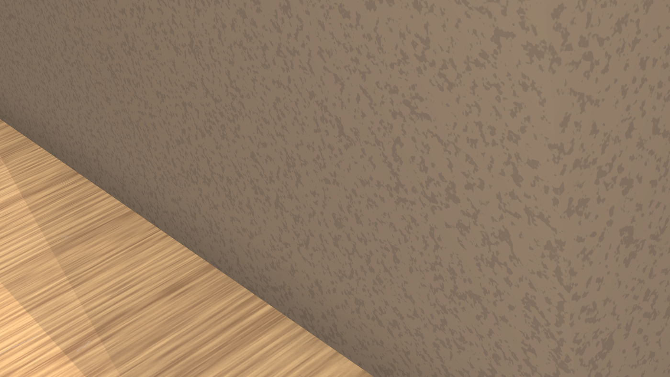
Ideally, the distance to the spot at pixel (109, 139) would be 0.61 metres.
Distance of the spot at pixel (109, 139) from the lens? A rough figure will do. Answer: 0.48 metres.
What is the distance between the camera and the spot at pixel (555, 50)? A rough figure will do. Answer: 0.2 metres.
